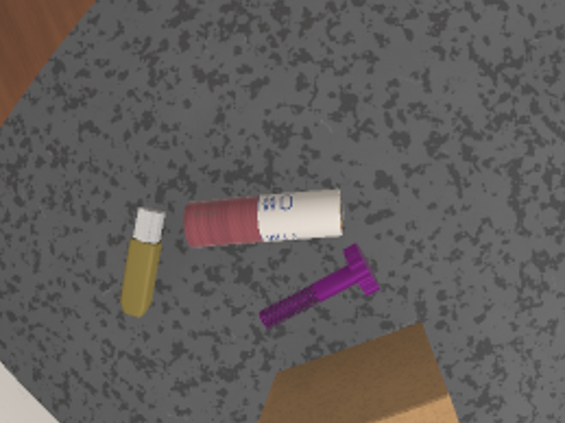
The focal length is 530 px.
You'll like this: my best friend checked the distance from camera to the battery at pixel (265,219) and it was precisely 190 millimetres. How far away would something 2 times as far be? That comes to 380 millimetres.
